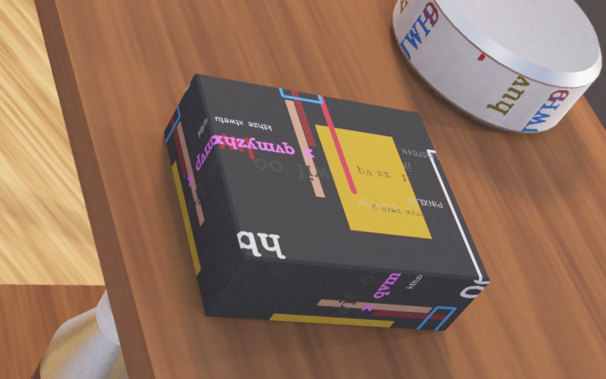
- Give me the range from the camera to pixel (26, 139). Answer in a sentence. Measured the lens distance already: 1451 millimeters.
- The depth of pixel (26, 139) is 1451 millimeters.
